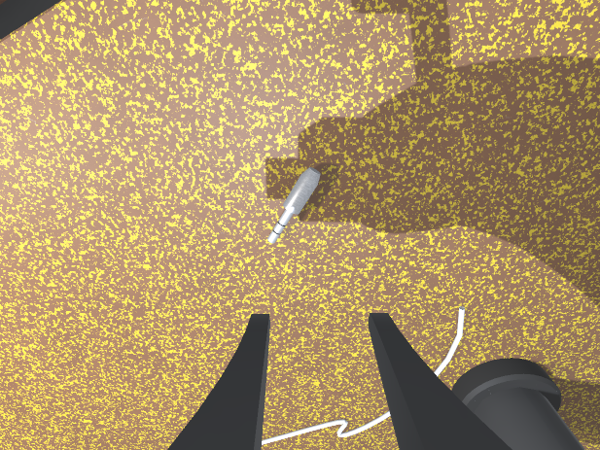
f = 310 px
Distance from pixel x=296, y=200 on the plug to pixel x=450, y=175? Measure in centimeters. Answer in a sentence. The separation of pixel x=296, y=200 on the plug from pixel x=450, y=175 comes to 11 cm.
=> Going straight from pixel x=296, y=200 on the plug to pixel x=450, y=175 covers 11 cm.
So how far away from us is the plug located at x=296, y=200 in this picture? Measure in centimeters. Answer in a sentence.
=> The distance between the lens and the plug located at x=296, y=200 is 22 cm.
